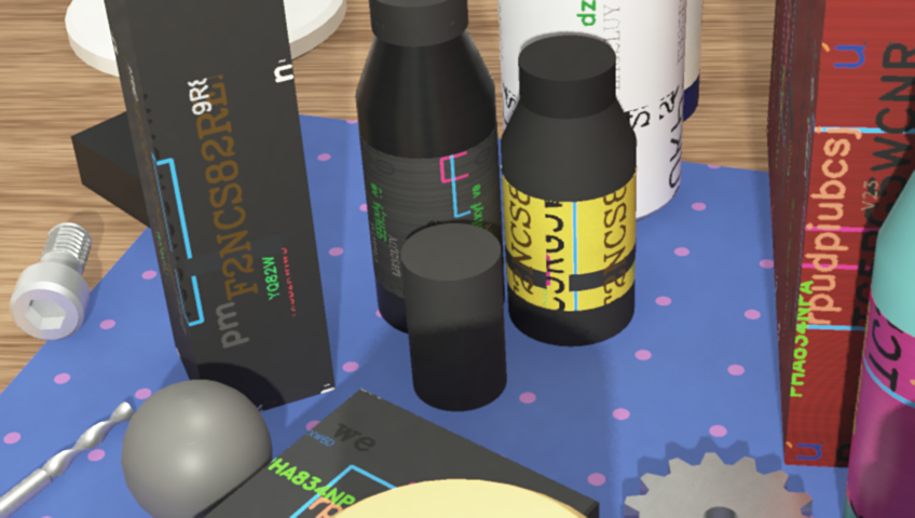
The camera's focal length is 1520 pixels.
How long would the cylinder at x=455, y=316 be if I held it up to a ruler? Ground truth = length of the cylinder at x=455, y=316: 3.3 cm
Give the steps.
Real span = 3.3 cm (from the question)
There's nothing to calculate: the length is 3.3 cm.
